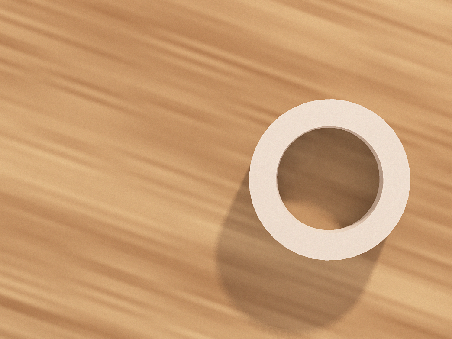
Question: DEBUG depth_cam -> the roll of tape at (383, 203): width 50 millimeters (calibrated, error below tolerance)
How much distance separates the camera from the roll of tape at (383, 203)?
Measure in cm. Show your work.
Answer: Real size = 5.0 cm (as stated)
Endpoints: (251, 197), (407, 162)
Size in the image = sqrt((407 - 251)**2 + (197 - 162)**2) = 160 px
Focal length ~ 1270 px
Depth = focal length * real size / size in the image = 1270 * 5.0 / 160 = 39.7 cm
